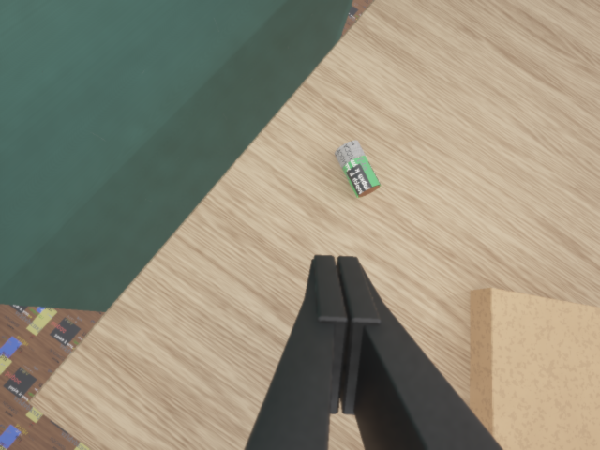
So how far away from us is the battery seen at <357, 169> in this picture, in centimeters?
Looks like 32.2 centimeters.
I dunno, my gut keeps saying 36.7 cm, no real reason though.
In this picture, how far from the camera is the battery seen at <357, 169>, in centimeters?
It's 32.2 centimeters away.
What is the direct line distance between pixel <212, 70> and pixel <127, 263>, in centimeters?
Roughly 40.4 centimeters in a straight line.
